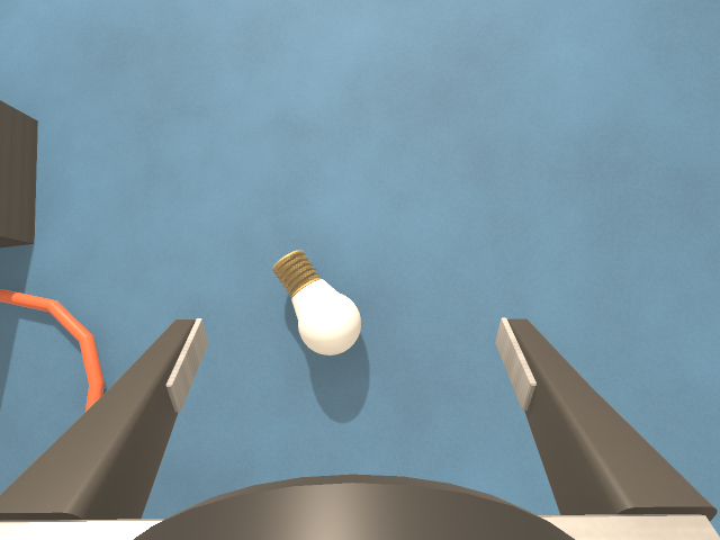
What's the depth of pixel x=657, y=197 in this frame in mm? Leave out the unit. 137
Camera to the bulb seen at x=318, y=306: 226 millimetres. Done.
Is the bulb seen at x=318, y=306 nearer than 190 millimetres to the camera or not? No.
